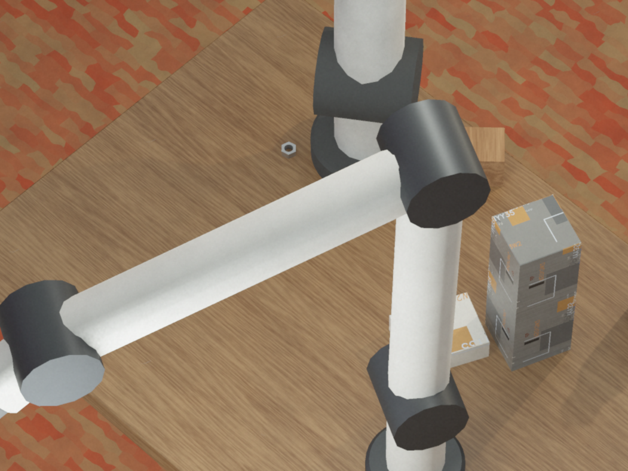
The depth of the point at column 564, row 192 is 4.36 meters.
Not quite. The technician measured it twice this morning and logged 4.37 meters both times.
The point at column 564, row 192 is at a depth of 4.37 meters.
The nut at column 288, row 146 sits 3.5 meters from the camera.
